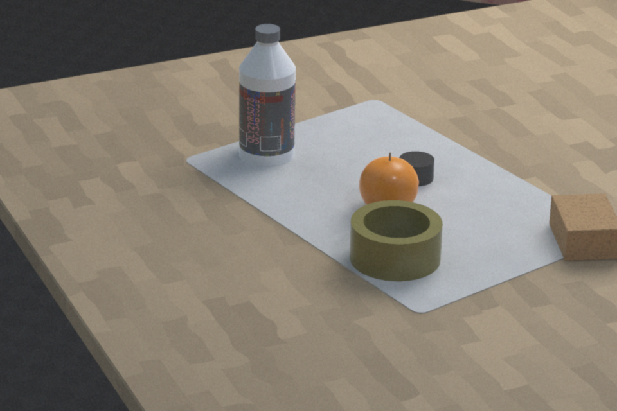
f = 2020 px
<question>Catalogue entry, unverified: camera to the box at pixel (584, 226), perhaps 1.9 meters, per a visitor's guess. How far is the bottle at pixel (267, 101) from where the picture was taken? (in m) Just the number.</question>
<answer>2.47</answer>
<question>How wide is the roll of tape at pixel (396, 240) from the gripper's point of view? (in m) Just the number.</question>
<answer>0.1</answer>
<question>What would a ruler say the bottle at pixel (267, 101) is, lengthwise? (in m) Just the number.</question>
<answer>0.18</answer>
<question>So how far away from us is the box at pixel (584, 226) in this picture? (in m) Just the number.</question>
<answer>2.31</answer>
